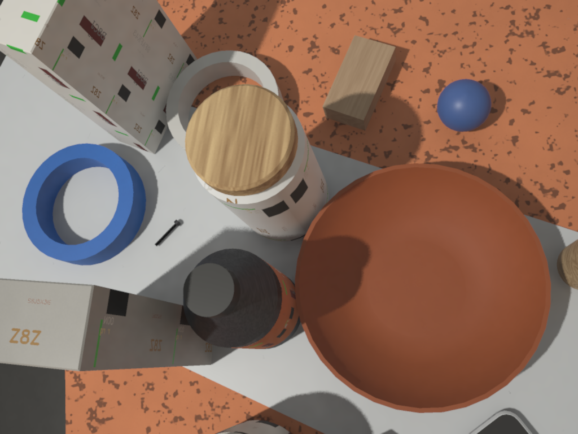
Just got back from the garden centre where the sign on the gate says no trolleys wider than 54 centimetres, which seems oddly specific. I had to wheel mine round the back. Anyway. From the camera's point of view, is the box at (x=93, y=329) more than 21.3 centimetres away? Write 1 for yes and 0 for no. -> 1
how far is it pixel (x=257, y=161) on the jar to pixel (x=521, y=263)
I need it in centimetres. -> The direct distance between pixel (x=257, y=161) on the jar and pixel (x=521, y=263) works out to 20.3 centimetres.
